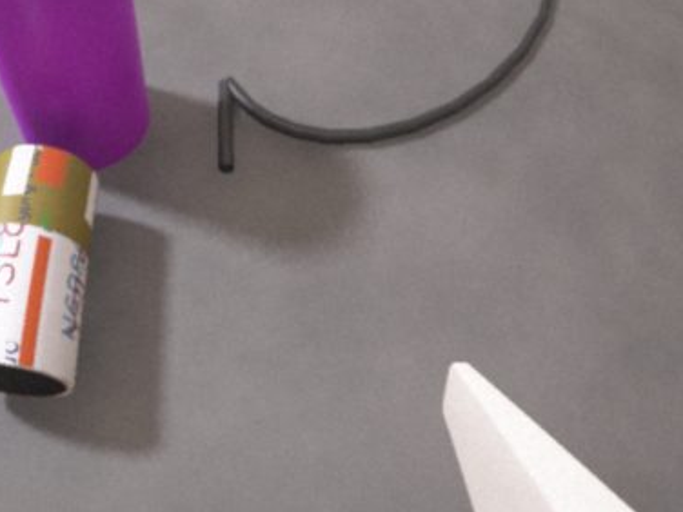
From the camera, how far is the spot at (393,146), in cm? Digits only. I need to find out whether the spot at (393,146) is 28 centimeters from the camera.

19.8

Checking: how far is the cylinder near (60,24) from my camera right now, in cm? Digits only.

12

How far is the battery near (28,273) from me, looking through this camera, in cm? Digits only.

12.1

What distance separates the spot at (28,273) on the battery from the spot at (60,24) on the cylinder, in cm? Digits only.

6.1

